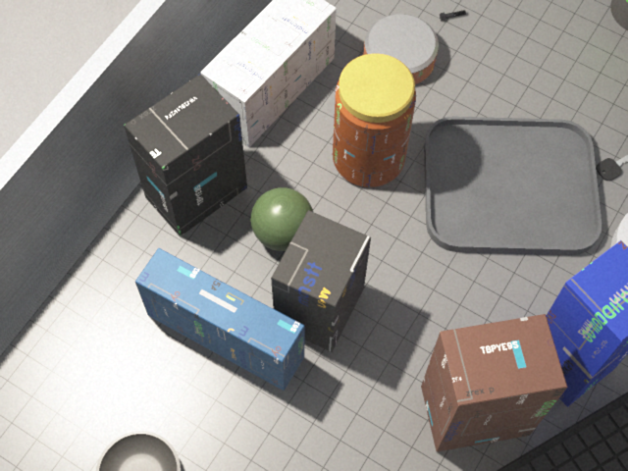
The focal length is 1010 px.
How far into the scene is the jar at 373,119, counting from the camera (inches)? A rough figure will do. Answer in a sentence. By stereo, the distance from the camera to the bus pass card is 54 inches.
Measured from the camera, the jar at 373,119 is 39 inches away.
